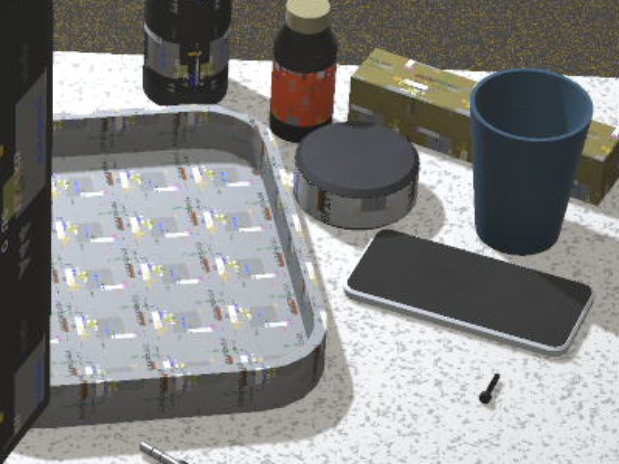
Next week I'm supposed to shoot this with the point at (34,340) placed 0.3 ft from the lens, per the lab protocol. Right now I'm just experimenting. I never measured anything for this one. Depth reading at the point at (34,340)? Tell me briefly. About 6.7 ft.
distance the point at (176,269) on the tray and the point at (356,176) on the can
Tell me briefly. 0.5 ft or so.
